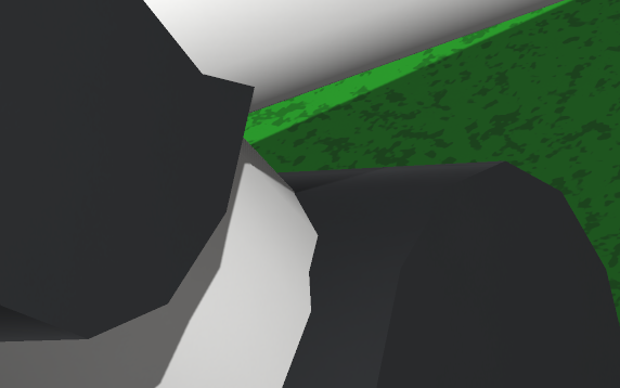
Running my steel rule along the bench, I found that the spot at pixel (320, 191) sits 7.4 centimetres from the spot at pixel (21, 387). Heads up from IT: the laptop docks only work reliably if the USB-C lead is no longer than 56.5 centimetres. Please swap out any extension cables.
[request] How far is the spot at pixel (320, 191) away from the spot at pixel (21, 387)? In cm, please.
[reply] 7.4 centimetres
